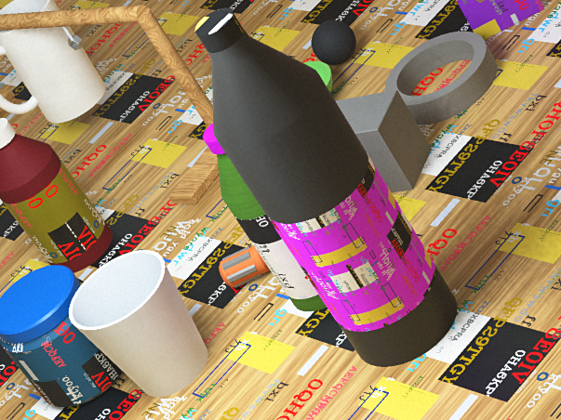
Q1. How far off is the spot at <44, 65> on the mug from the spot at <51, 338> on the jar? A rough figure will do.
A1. 0.4 meters

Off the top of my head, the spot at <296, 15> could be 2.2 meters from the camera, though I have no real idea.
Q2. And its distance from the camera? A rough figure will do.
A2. 2.1 meters

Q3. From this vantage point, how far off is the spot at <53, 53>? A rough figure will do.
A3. 2 meters

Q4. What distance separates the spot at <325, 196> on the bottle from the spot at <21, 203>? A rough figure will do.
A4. 0.5 meters

